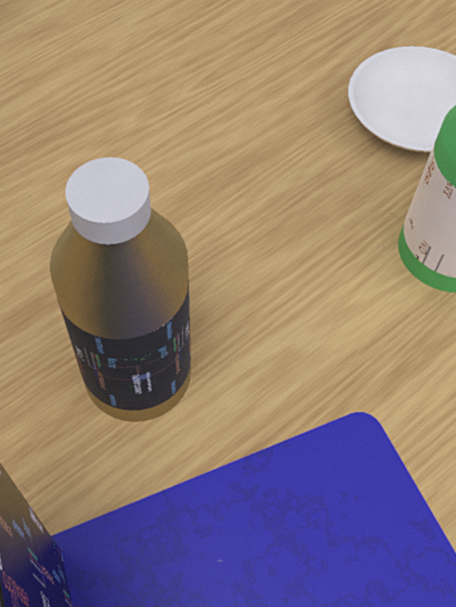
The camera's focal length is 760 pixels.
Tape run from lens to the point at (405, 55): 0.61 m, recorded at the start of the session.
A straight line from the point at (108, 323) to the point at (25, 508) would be 0.091 m long.
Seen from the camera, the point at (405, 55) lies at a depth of 0.61 m.
